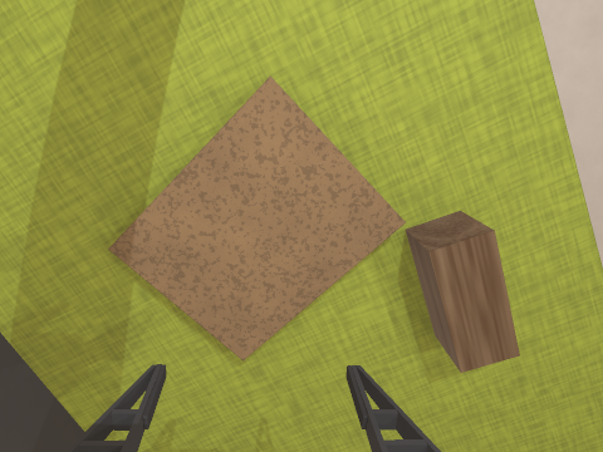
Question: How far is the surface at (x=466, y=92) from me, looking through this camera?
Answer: 29.8 cm

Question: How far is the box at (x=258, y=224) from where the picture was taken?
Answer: 28.6 cm

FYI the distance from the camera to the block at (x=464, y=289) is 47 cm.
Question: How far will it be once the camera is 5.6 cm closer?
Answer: 41.4 cm

